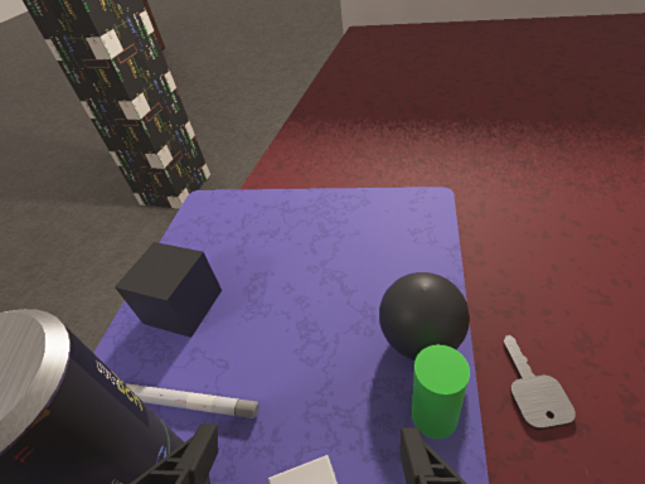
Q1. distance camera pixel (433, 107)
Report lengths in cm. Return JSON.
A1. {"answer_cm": 45.2}

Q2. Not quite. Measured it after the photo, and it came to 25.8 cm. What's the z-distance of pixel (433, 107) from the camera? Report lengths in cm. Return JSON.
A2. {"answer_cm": 25.8}

